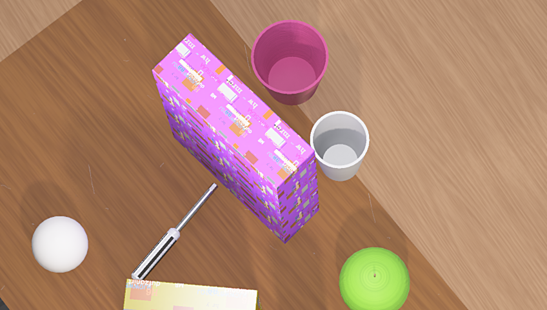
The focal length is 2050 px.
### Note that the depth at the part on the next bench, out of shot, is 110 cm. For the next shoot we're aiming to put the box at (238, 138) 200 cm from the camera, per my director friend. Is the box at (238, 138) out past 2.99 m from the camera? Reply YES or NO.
NO

